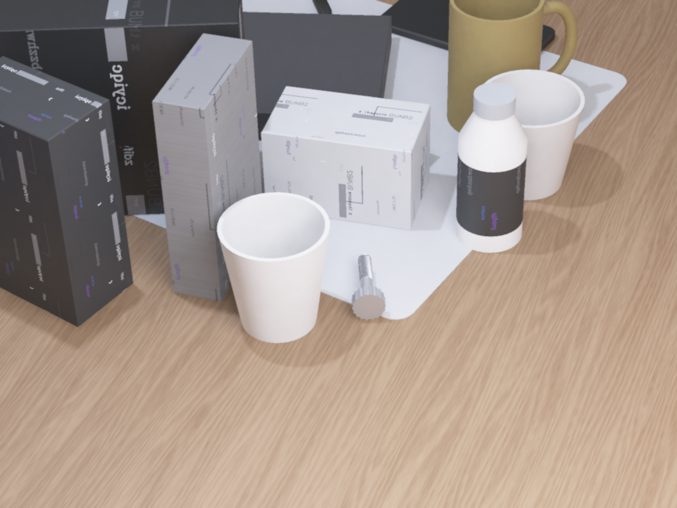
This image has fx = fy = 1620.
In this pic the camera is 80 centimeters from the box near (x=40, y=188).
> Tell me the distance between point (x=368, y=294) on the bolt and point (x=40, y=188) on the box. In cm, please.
17.6
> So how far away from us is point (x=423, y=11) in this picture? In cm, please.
108.4
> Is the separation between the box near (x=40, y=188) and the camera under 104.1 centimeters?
yep
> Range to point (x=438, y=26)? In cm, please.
106.7
